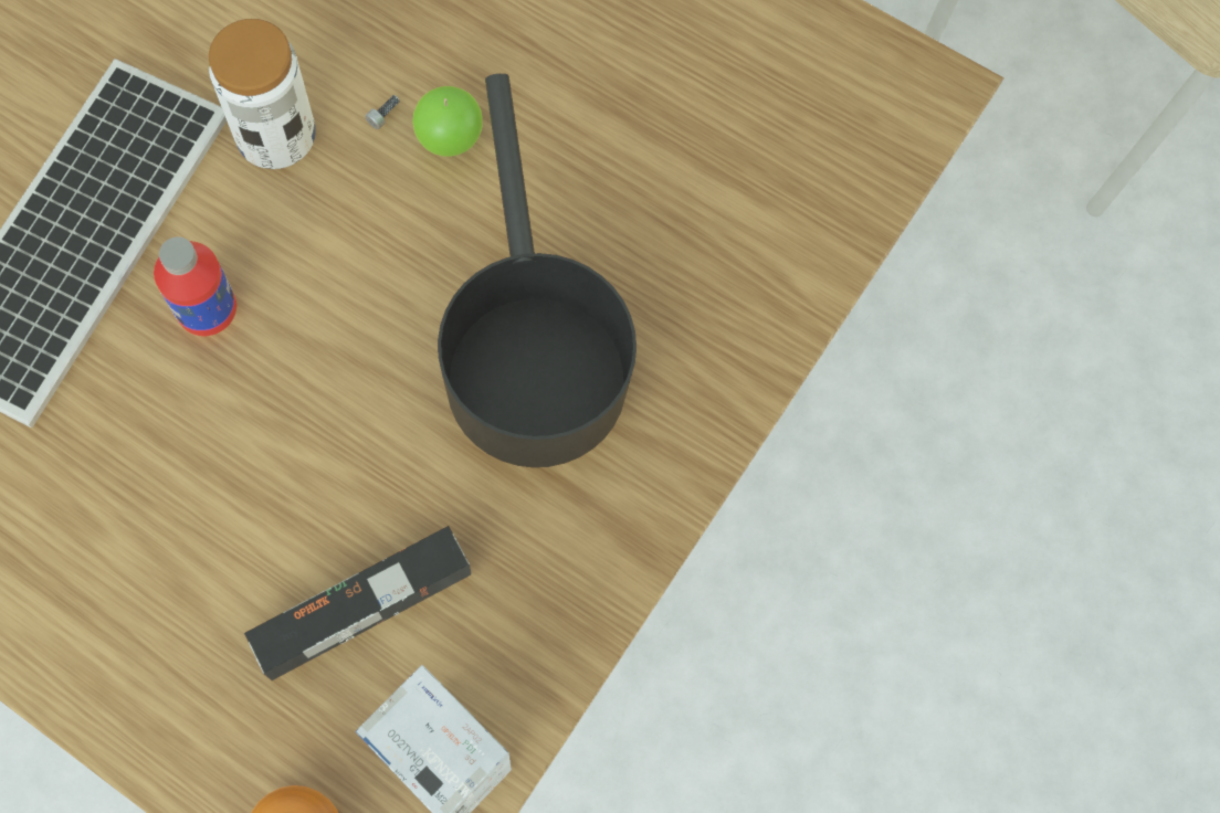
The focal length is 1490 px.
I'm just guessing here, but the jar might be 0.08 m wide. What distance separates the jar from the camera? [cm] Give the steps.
Physical span ≈ 7.4 cm
Edge pixels: (222, 106), (302, 80)
Apparent span = √((302 - 222)² + (106 - 80)²) = 84 px
Depth = focal length · physical span / apparent span = 1490 · 7.4 / 84 = 131.3 cm
